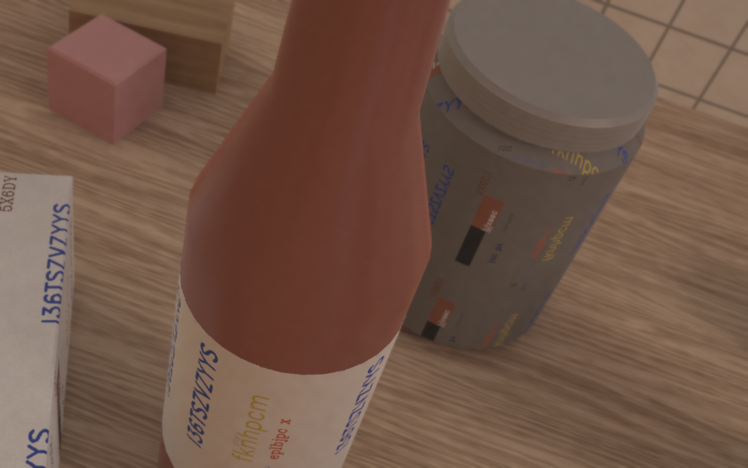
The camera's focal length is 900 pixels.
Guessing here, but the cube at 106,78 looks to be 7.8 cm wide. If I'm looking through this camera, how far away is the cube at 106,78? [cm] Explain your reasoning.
True size ≈ 5.8 cm
Opposite edges: (50, 46), (159, 108)
Apparent size = √((159 - 50)² + (108 - 46)²) = 125 px
Distance from the camera = focal length × true size / apparent size = 900 × 5.8 / 125 = 41.8 cm
